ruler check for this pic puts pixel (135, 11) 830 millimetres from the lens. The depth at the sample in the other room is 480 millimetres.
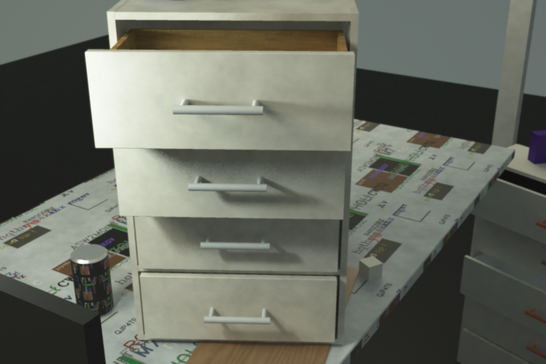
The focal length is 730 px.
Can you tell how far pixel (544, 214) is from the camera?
Approximately 1629 millimetres.

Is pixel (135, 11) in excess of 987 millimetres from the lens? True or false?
False.

